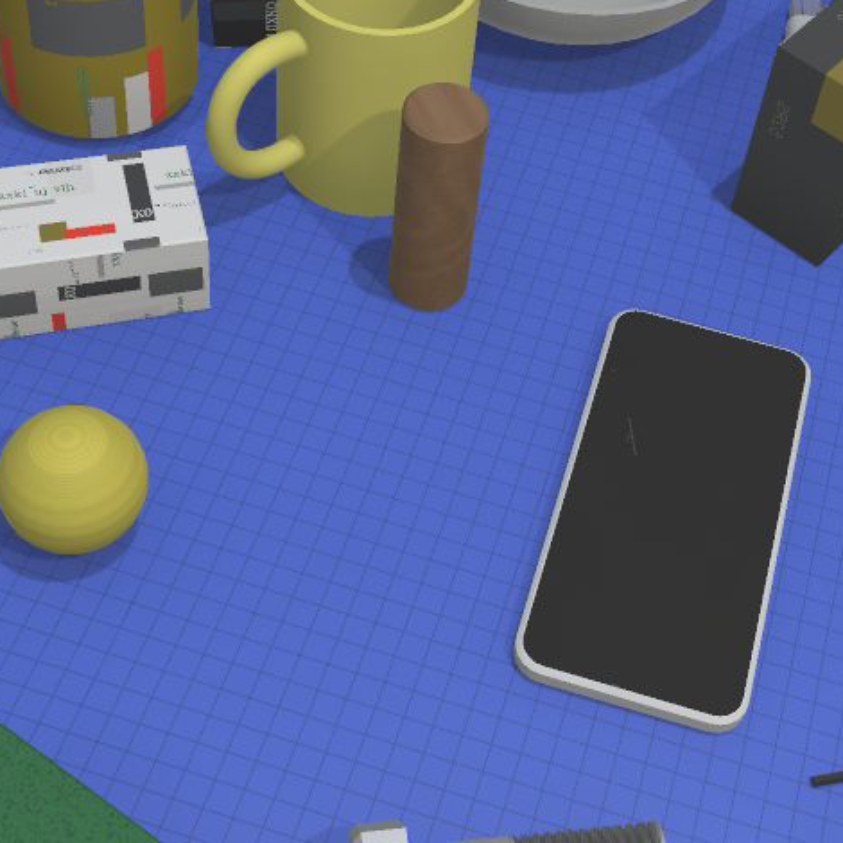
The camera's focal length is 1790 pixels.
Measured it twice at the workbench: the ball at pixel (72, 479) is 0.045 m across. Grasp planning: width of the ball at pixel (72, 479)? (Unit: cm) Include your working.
True size = 4.5 cm, as given
No estimate is needed, so the answer is 4.5 cm.
